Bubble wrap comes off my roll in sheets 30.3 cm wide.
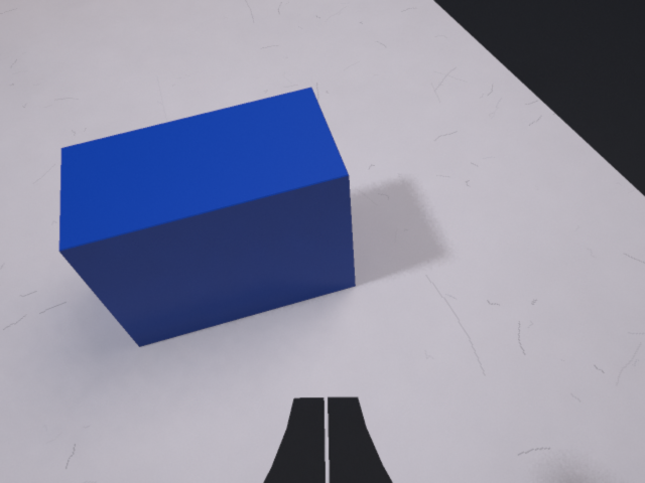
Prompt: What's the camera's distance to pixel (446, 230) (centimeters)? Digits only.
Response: 31

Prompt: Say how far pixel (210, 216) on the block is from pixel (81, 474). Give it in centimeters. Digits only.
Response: 13.6

